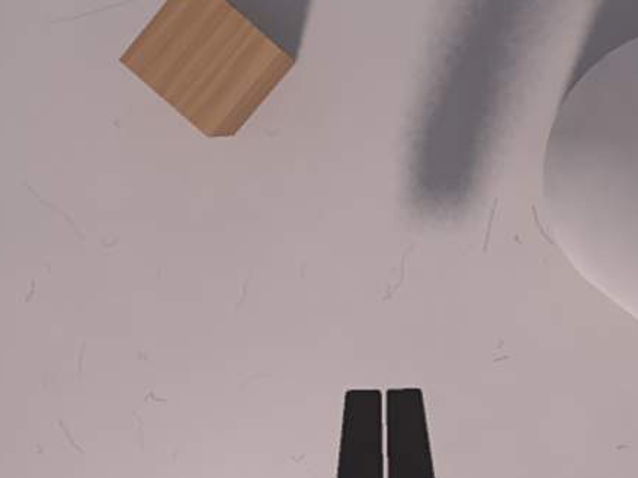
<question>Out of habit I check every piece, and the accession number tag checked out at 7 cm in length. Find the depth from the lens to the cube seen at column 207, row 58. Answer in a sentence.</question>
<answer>The depth of the cube seen at column 207, row 58 is 14.9 cm.</answer>
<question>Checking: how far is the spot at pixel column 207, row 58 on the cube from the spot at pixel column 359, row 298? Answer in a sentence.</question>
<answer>Between the spot at pixel column 207, row 58 on the cube and the spot at pixel column 359, row 298, the distance is 7.5 cm.</answer>
